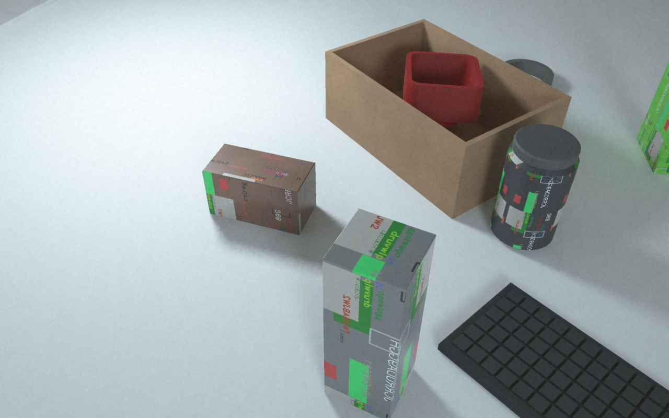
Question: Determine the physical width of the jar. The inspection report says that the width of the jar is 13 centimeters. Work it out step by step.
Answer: True size ≈ 13.0 cm (as stated)
There's nothing to calculate: the width is 13.0 cm.
